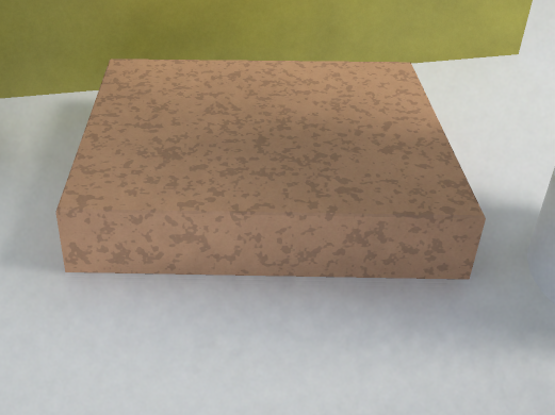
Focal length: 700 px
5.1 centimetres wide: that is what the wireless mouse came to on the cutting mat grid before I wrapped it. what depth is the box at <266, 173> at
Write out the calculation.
True size ~ 15.2 cm
Opposite edges: (72, 164), (462, 171)
Size in the image = sqrt((462 - 72)**2 + (171 - 164)**2) = 390 px
Distance from the camera = focal length * true size / size in the image = 700 * 15.2 / 390 = 27.3 cm
